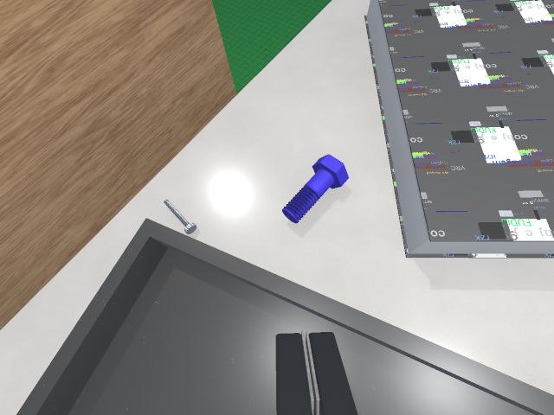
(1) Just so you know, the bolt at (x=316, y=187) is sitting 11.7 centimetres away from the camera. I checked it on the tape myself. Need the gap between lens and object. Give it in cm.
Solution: The answer is 11.7 centimeters.
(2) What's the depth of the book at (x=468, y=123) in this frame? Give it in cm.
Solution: 11 centimeters.
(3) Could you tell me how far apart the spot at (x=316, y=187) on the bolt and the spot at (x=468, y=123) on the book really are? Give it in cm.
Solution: I get 6.6 centimeters.
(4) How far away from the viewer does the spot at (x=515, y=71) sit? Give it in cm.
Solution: The depth is 11.9 centimeters.
